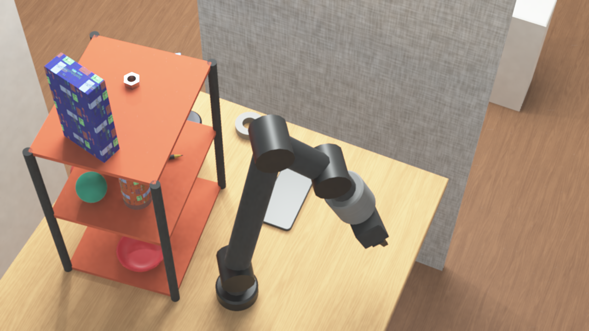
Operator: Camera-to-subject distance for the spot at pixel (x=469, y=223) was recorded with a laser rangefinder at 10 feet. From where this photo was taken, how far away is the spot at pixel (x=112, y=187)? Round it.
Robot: about 6 feet
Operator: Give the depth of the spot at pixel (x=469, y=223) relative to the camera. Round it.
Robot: 10 feet
